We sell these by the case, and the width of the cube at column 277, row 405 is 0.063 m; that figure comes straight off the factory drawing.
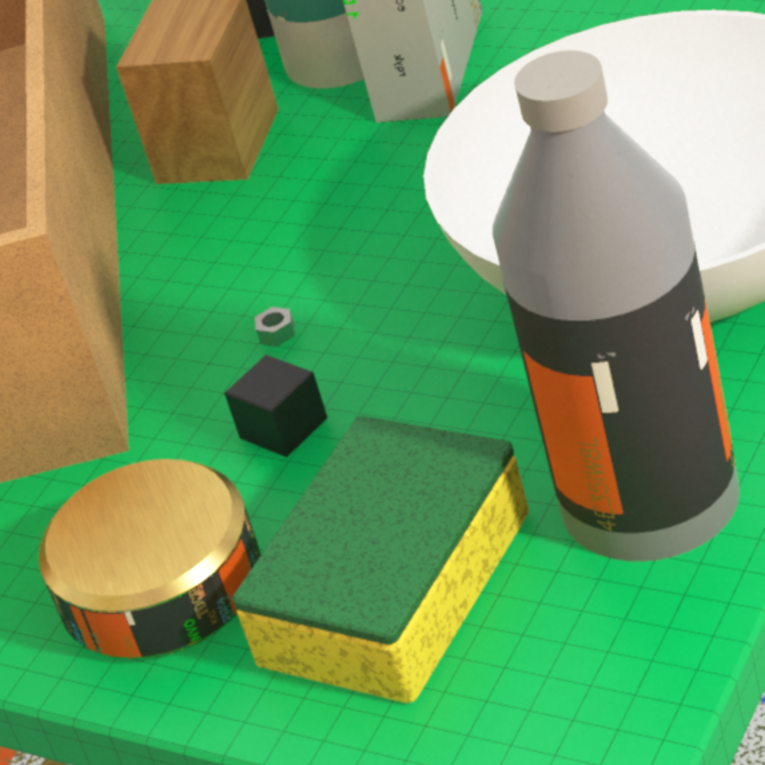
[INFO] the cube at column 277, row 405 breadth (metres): 0.063
